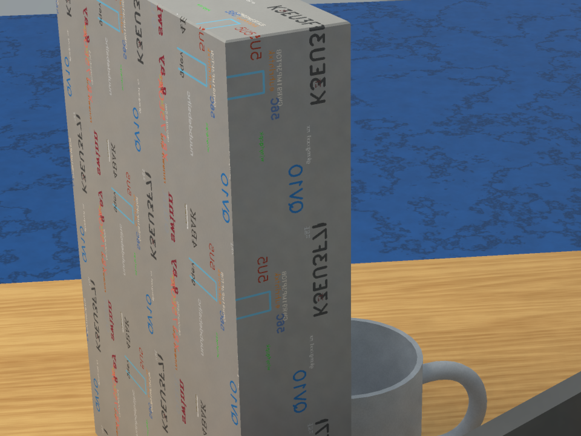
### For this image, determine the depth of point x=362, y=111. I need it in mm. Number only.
3756

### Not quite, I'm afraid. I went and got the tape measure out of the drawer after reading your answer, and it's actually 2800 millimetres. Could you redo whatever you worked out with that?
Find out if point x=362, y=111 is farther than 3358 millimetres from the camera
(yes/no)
No

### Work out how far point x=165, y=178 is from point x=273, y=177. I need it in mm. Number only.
55

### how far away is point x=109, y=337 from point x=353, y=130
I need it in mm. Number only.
2184

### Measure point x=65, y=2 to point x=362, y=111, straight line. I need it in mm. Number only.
2328

